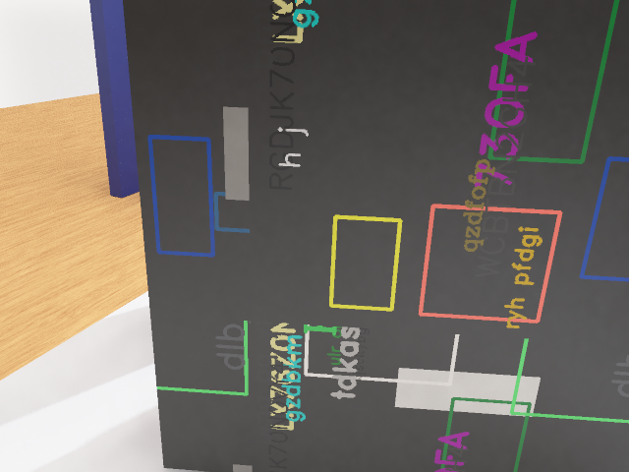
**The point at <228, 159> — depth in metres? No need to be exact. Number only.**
0.19

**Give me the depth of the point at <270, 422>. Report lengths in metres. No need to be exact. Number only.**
0.23

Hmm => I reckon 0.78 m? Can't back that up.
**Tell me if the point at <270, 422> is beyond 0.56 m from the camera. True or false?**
false

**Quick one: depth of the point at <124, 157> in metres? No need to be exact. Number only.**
2.7

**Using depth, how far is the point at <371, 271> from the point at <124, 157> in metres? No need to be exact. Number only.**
2.7

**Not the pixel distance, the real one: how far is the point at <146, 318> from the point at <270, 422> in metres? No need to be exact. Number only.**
0.16

